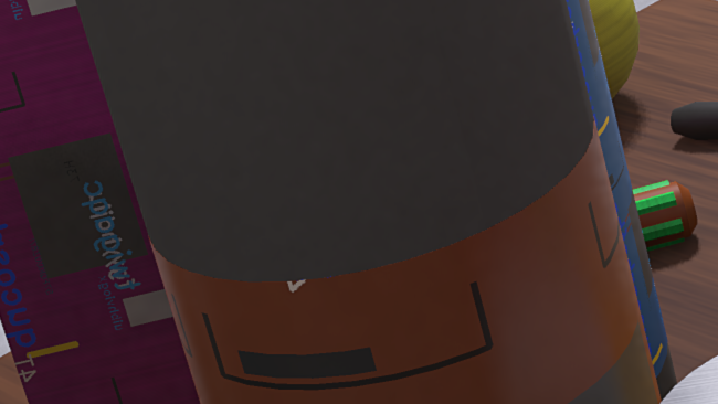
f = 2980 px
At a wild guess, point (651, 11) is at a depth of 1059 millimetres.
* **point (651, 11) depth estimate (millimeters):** 1025
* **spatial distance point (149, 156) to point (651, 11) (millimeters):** 506
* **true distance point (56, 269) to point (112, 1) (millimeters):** 258
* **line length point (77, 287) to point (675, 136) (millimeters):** 232
